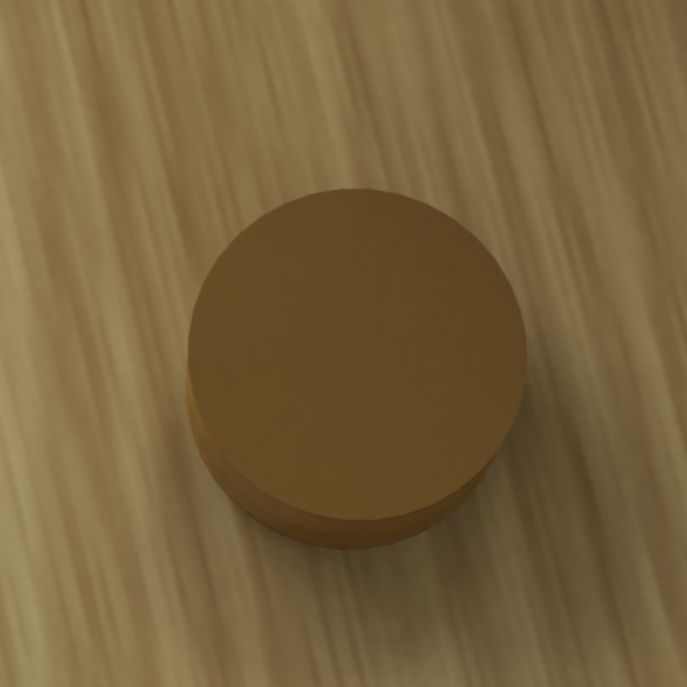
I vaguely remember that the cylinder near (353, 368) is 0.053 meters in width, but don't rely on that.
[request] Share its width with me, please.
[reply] approximately 0.049 meters
